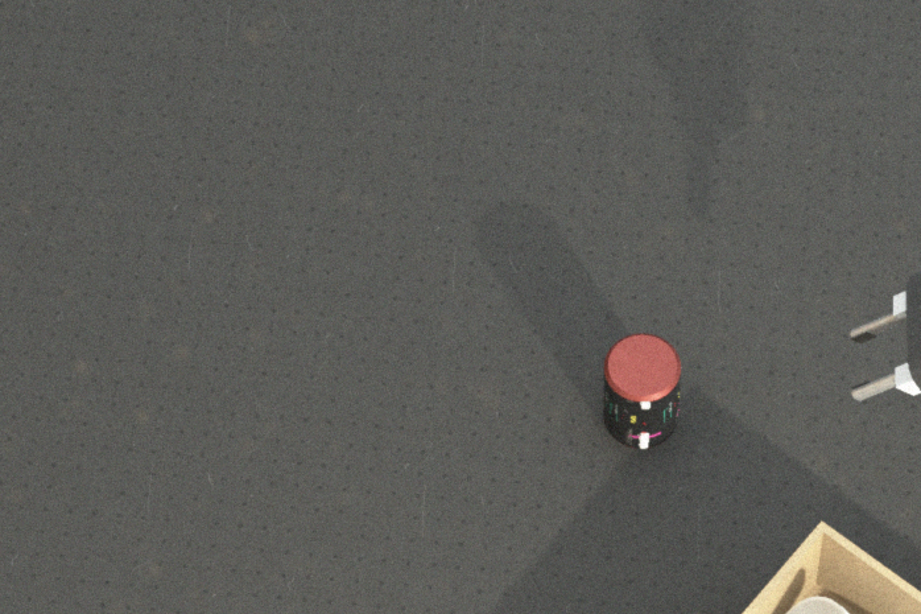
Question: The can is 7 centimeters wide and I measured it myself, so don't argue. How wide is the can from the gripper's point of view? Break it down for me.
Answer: Real size ≈ 7.0 cm (your figure)
So the width is 7.0 cm.
